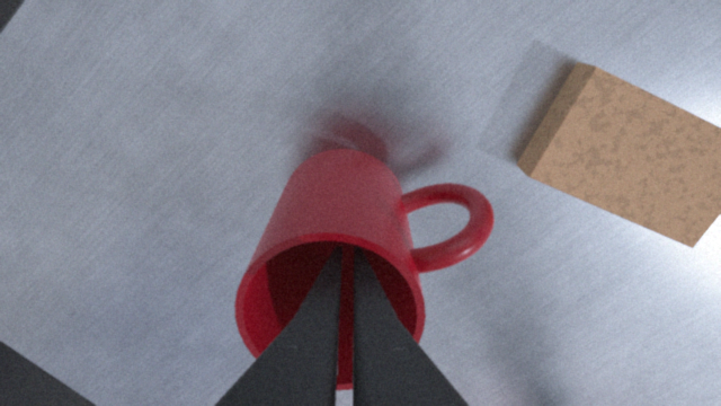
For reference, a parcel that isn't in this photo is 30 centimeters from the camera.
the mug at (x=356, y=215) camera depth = 16.7 centimeters.
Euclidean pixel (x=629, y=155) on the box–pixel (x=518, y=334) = 13 centimeters.
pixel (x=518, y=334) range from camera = 29 centimeters.
